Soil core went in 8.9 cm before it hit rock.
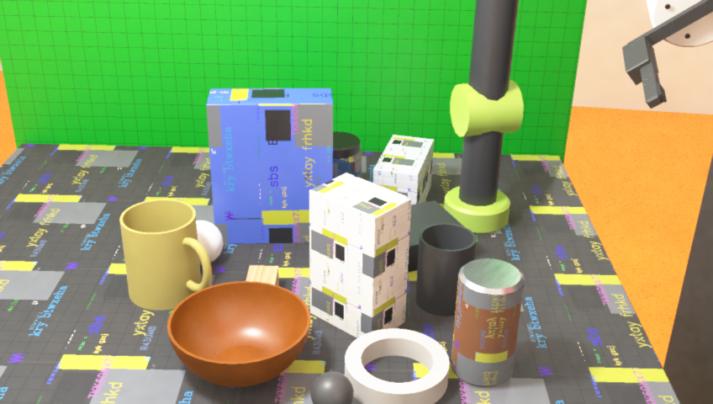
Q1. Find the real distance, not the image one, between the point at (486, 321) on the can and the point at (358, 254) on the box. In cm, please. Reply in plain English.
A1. Around 15.6 cm.

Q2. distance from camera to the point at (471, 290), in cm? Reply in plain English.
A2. Looks like 83.3 cm.

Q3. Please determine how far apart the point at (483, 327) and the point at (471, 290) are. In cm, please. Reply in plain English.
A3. Close to 4.2 cm.

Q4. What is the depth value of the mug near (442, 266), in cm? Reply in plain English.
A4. Maybe 96.4 cm.

